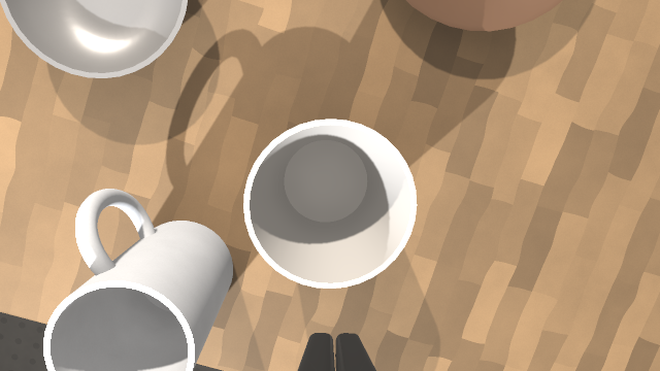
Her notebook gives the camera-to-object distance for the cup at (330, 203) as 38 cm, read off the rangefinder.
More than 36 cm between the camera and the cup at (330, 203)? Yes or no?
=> yes
